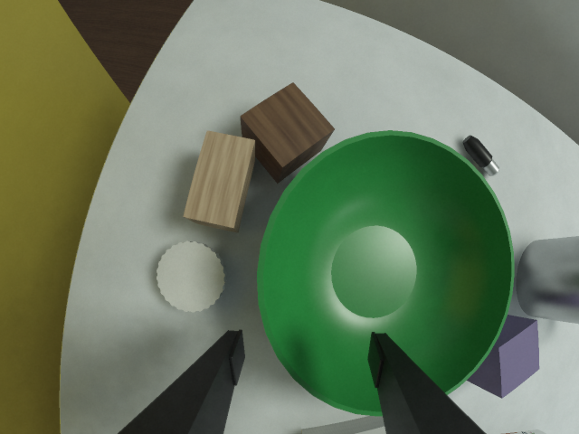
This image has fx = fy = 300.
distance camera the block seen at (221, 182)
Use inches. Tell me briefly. About 6.2 inches.
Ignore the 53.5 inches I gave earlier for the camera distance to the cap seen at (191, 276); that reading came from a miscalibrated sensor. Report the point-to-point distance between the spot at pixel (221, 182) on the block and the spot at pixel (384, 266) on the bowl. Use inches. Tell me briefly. The distance is about 4.8 inches.
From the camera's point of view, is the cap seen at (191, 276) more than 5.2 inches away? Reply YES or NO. YES
